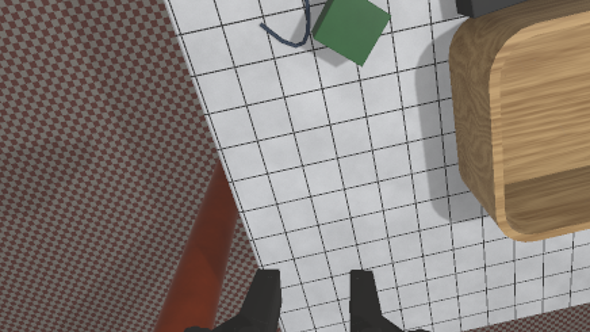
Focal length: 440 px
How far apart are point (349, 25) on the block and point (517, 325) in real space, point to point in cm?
171.8 cm
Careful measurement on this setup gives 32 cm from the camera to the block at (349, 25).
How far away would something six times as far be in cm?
192 cm
